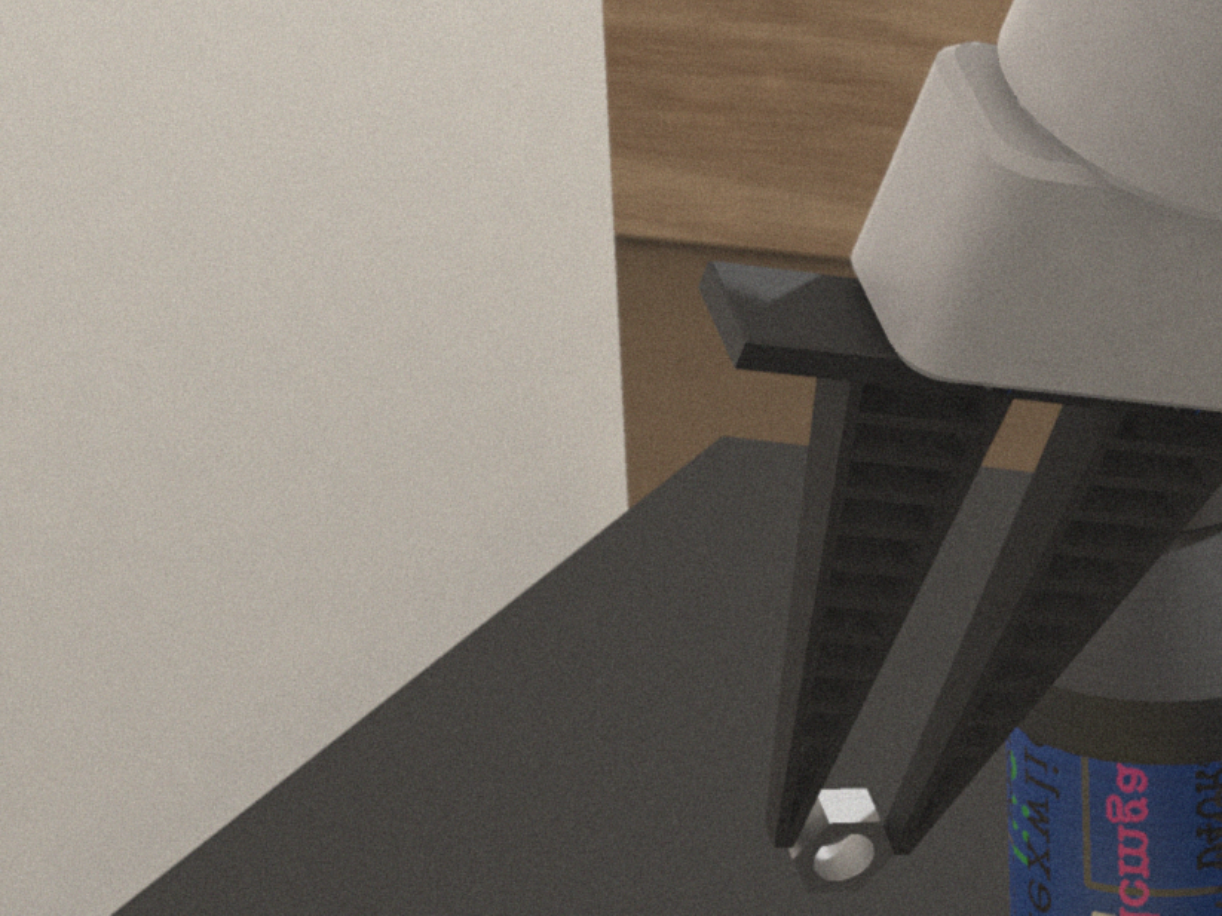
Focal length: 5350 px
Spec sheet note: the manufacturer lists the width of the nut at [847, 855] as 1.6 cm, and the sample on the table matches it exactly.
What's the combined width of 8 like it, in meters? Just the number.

0.128

